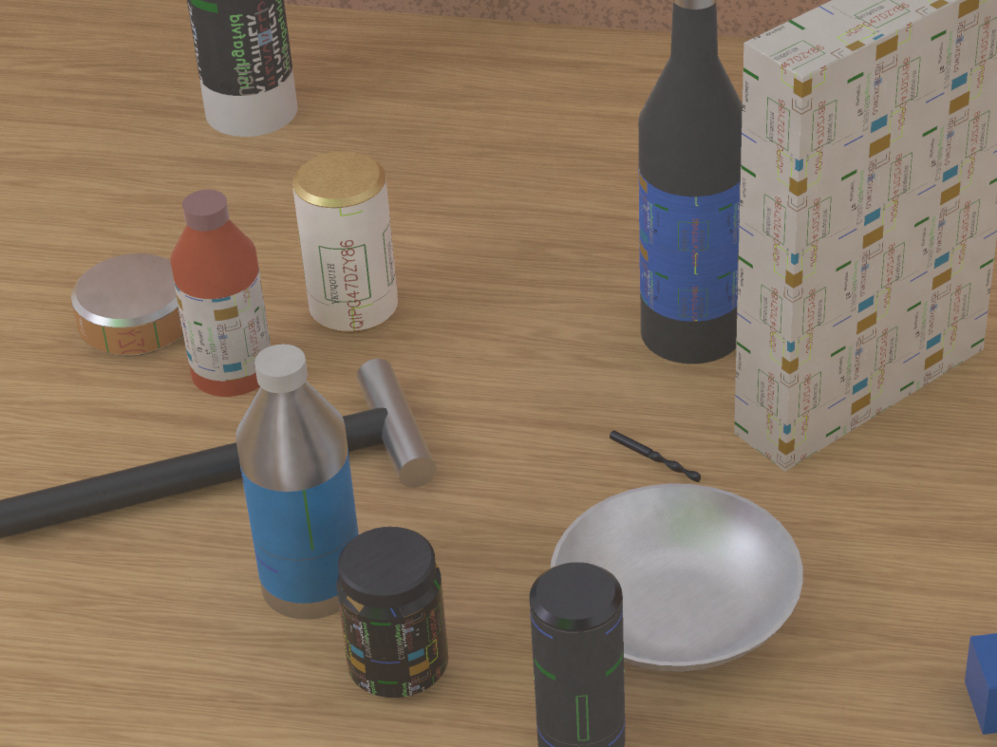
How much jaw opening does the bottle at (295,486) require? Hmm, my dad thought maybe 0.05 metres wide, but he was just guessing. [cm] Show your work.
Depth ≈ 140.1 cm
Edge pixels: (244, 490), (351, 473)
Apparent size = √((351 − 244)² + (490 − 473)²) = 108 px
Focal length ≈ 2280 px
Actual size = depth × apparent size ÷ focal length = 140.1 × 108 ÷ 2280 = 6.6 cm
